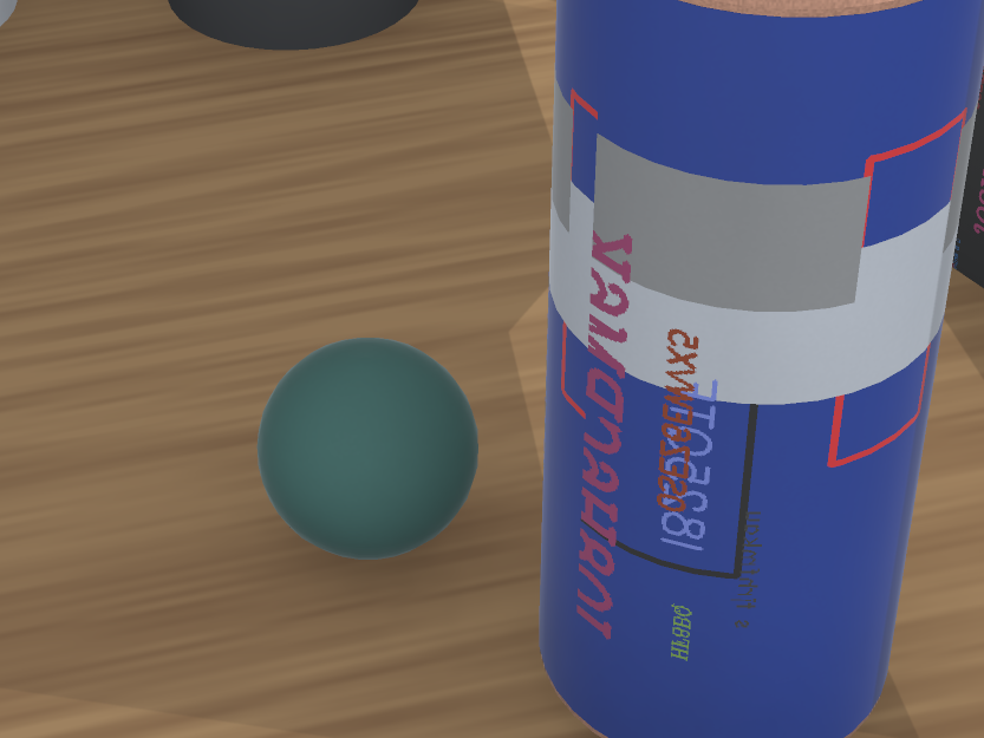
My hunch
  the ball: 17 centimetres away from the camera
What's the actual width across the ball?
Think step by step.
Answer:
Depth ~ 35.8 cm
Edges: (258, 448), (477, 448)
Span in pixels = 477 - 258 = 219 px
Focal length ~ 2260 px
True span = depth * span in pixels / focal length = 35.8 * 219 / 2260 = 3.5 cm
